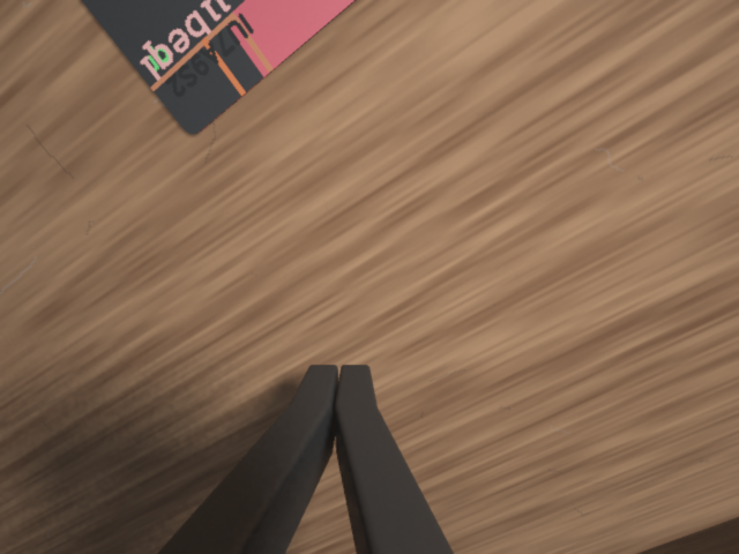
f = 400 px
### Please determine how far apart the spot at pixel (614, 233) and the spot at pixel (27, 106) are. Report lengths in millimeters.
161 mm.

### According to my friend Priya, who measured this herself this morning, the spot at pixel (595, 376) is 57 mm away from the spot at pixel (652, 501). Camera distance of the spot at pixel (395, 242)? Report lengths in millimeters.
114 mm.

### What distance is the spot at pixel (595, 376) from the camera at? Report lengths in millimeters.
125 mm.

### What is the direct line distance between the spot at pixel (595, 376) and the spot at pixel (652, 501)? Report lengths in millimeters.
57 mm.

